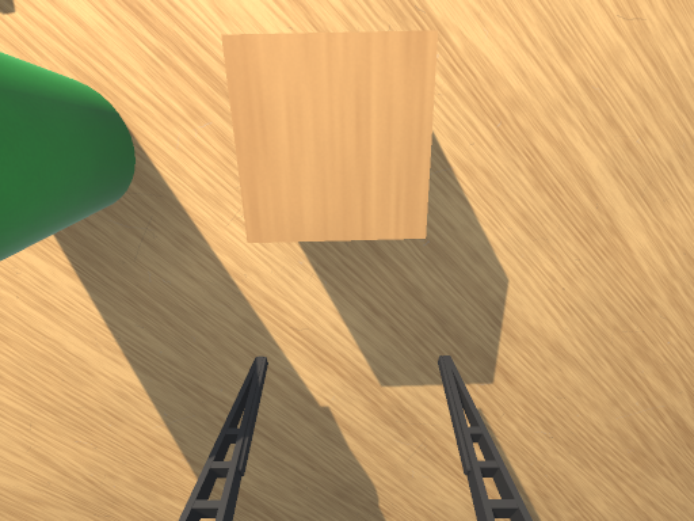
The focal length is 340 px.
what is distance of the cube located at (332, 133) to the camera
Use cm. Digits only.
8.3
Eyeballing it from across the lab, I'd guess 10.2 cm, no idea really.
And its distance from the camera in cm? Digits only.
8.3
